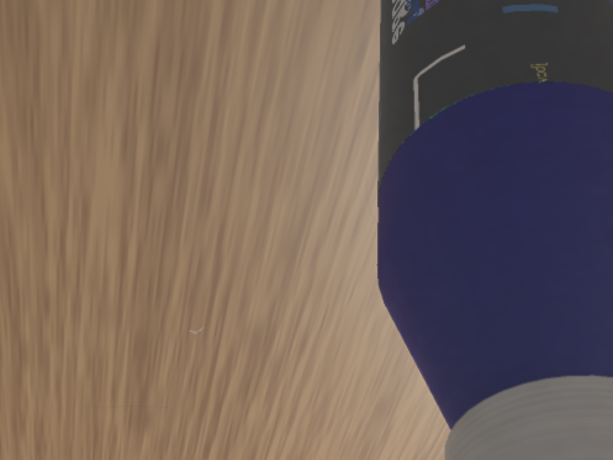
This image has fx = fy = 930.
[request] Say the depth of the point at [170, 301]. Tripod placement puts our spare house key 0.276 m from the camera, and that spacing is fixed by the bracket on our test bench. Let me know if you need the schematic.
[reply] 0.292 m.
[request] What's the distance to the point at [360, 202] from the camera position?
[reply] 0.258 m.
